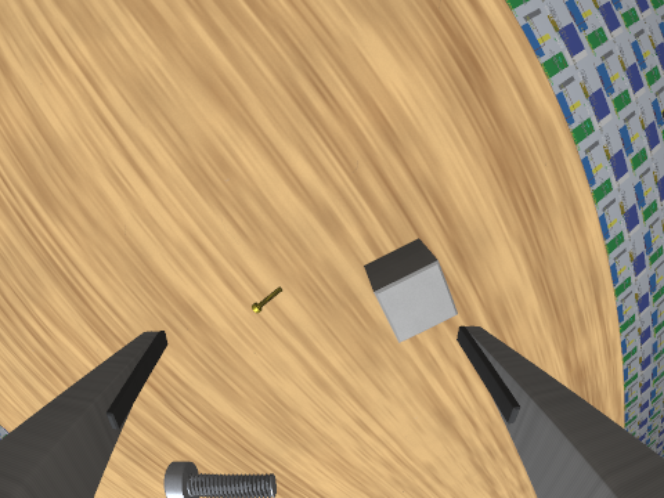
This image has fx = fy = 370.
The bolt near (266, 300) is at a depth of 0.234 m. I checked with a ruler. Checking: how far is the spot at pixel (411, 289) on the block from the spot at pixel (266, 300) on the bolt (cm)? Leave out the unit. 9.3
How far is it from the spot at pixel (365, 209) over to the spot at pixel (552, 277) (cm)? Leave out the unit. 15.9
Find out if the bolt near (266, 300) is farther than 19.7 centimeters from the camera yes
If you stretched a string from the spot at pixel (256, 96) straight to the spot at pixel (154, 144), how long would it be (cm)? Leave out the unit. 6.8
